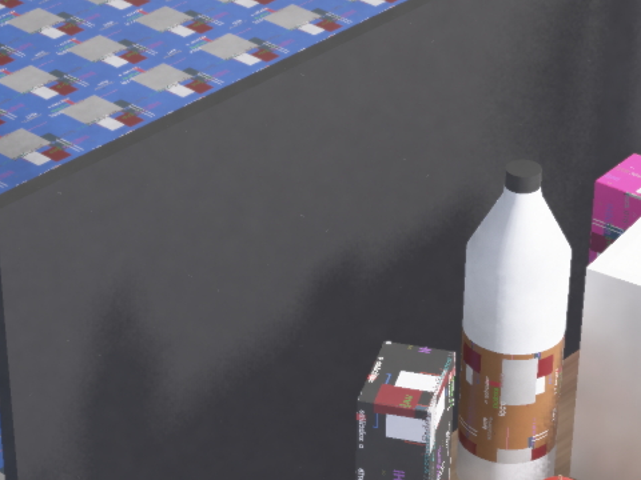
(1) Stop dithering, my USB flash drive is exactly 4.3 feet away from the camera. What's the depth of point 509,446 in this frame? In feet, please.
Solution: 6.7 feet
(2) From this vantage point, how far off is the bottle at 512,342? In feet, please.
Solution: 6.5 feet
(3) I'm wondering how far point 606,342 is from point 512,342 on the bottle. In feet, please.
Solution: 0.3 feet
